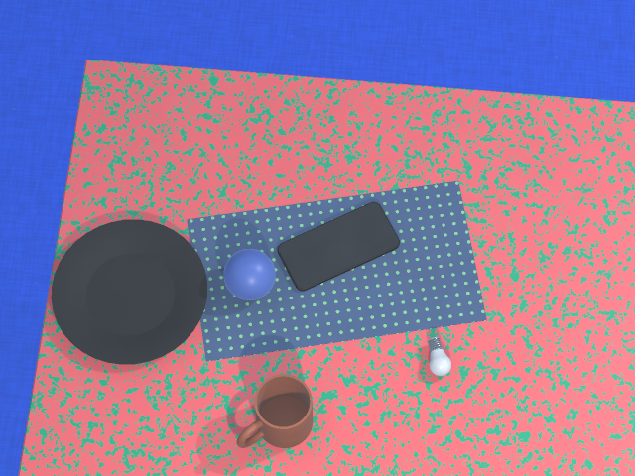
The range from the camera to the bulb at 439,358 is 7.6 ft.
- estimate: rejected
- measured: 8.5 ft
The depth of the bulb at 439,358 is 8.5 ft.
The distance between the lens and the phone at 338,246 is 8.8 ft.
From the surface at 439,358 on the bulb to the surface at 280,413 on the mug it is 0.8 ft.
